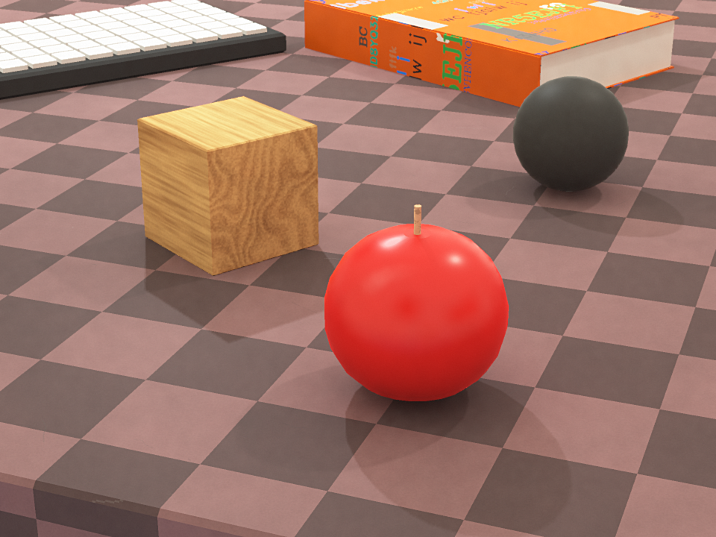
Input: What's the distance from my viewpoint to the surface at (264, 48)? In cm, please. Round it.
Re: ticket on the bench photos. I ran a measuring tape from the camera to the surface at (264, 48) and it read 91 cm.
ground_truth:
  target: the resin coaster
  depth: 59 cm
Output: 91 cm
